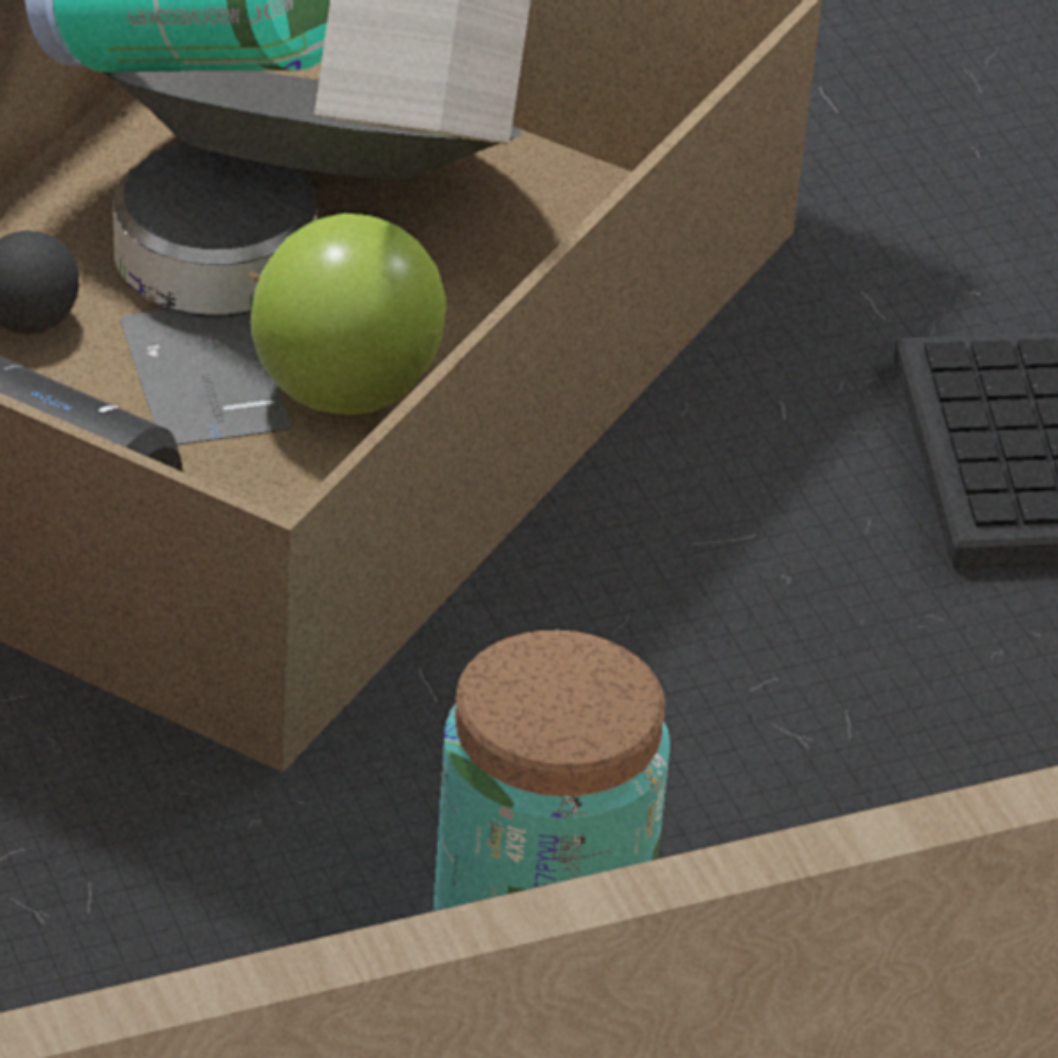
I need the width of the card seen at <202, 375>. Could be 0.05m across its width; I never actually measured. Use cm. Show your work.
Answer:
Distance ≈ 188.7 cm
Edges: (145, 392), (257, 356)
Span in the image = √((257 - 145)² + (392 - 356)²) = 118 px
Focal length ≈ 4600 px
Physical span = distance · span in the image / focal length = 188.7 · 118 / 4600 = 4.8 cm
